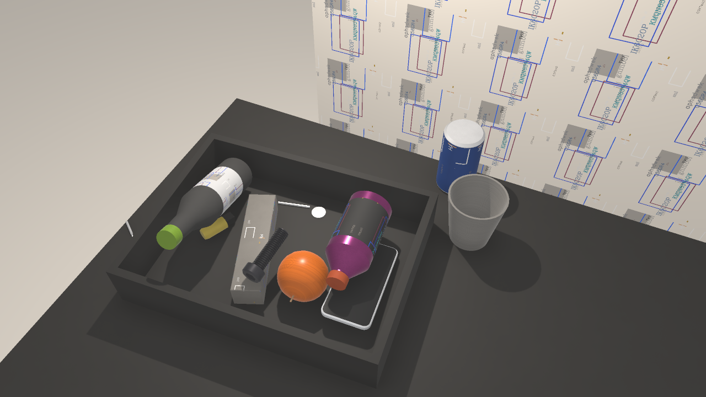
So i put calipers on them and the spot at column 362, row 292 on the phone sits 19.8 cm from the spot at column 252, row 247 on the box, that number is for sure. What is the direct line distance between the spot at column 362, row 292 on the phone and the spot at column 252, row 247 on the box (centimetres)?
I get 19.8 cm.
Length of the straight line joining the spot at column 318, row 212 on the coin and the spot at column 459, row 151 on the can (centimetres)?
I get 27.7 cm.
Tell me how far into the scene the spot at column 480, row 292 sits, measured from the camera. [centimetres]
95.1 cm from the camera.
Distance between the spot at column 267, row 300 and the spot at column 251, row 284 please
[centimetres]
I get 4.7 cm.
